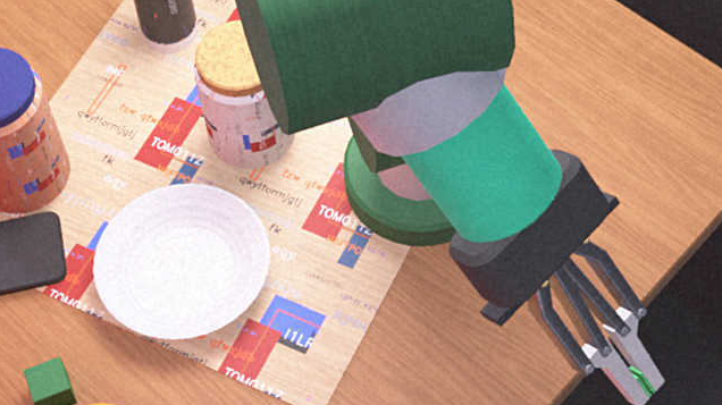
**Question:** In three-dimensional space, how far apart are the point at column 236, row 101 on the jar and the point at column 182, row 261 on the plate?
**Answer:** 0.16m

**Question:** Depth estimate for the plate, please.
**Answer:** 1.34m

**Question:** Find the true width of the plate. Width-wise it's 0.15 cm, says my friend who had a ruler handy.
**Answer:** 0.15 cm can't be right. It looks like about 0.15m.

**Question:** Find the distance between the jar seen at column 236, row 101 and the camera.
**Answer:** 1.3m

